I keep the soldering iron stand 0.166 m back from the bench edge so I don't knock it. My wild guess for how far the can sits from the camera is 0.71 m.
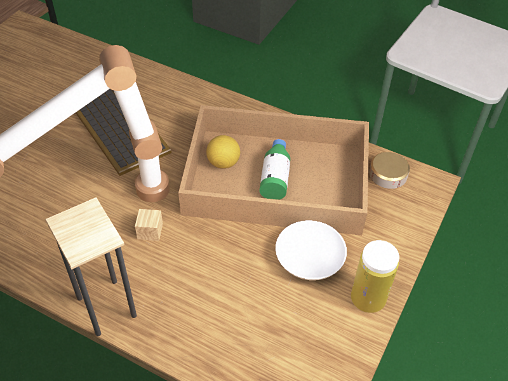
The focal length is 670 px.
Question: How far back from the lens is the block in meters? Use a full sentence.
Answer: The camera sees the block at a depth of 1.328 m.

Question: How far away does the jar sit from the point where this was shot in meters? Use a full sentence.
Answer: In camera coordinates, the jar has a depth of 1.161 m.

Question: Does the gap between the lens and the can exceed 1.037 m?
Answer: Yes.

